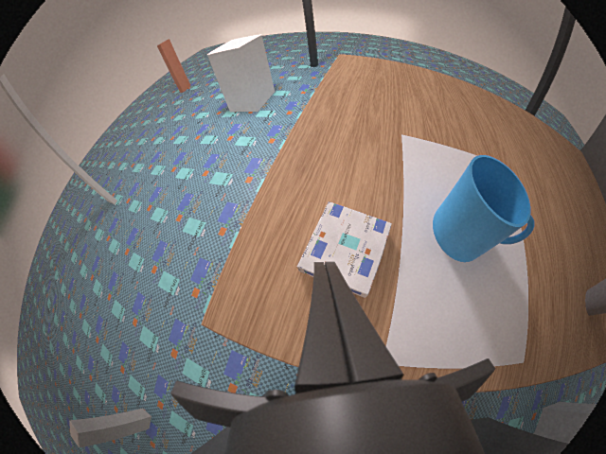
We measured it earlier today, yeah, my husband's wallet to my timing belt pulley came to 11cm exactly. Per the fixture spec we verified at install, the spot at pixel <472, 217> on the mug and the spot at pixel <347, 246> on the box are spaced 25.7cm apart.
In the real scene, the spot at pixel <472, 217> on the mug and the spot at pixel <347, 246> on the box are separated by 25.7cm, point to point.
